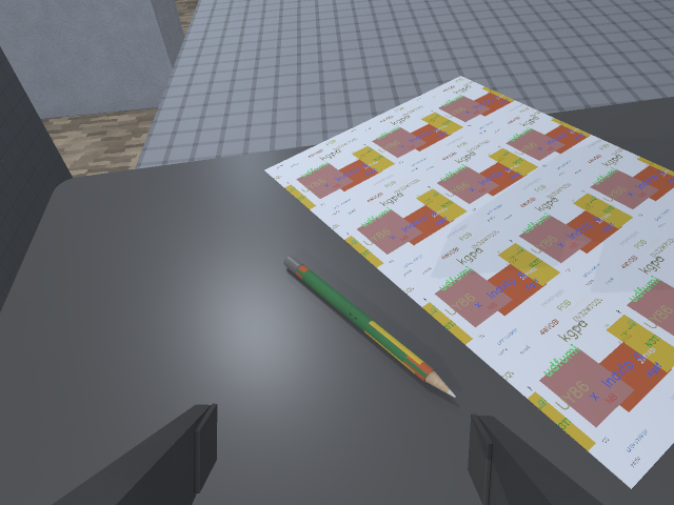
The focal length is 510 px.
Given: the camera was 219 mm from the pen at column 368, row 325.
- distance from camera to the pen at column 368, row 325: 219 mm
